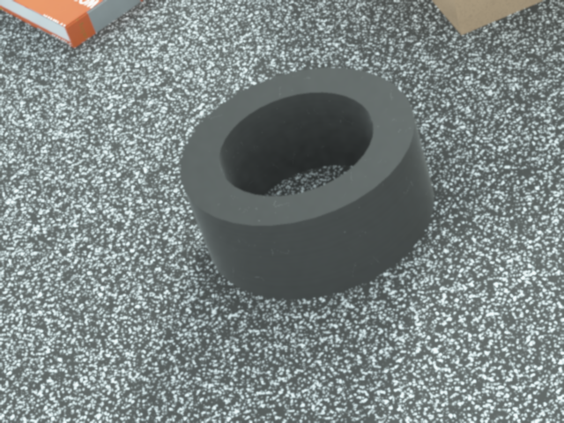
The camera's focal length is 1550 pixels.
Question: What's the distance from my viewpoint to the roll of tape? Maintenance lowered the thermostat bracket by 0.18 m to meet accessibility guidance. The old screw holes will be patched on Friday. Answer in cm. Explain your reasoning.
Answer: Actual size ≈ 11.2 cm
Edge pixels: (196, 221), (421, 146)
Size in the image = √((421 - 196)² + (221 - 146)²) = 237 px
Depth = focal length · actual size / size in the image = 1550 · 11.2 / 237 = 73.2 cm
